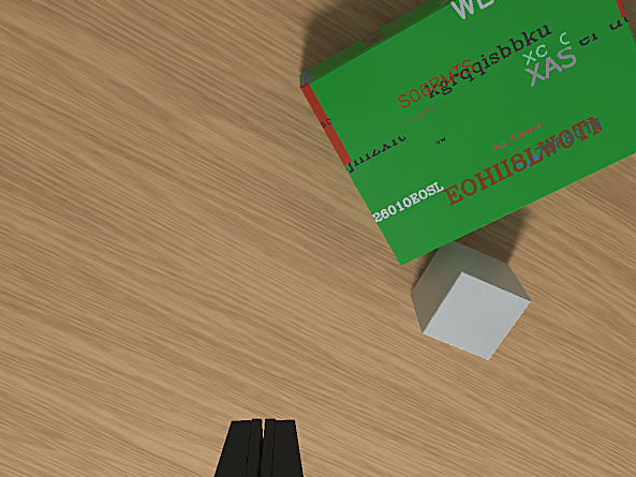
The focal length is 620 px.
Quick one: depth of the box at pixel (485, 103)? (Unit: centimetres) 24
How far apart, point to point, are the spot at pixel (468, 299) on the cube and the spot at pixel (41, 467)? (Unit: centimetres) 25.8
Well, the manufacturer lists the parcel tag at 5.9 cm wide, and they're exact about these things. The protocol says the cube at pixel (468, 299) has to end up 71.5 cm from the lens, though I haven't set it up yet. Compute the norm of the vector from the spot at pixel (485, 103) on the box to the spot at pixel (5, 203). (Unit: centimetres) 21.4
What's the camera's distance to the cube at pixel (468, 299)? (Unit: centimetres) 26.8
